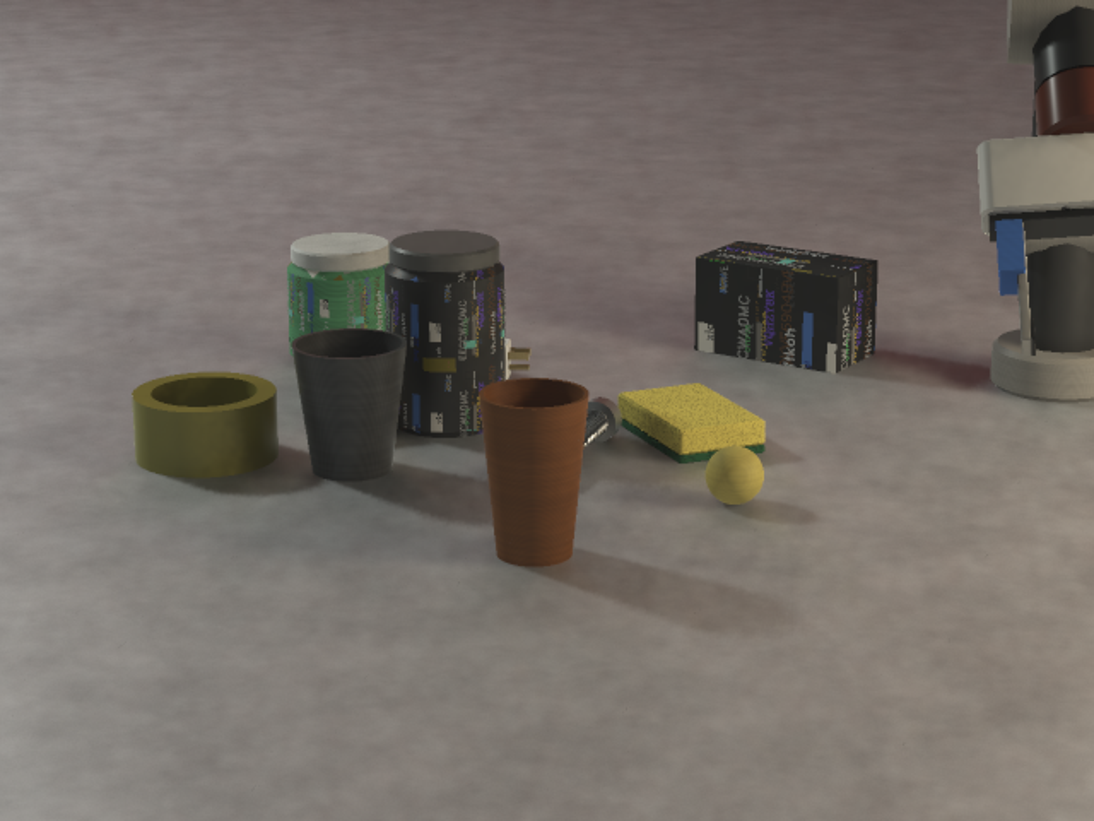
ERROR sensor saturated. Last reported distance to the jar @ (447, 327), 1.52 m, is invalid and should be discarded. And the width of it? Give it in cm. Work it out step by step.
Depth ≈ 181.1 cm
Endpoints: (399, 335), (503, 333)
Apparent size = √((503 - 399)² + (335 - 333)²) = 104 px
Focal length ≈ 2480 px
Real size = depth · apparent size / focal length = 181.1 · 104 / 2480 = 7.6 cm
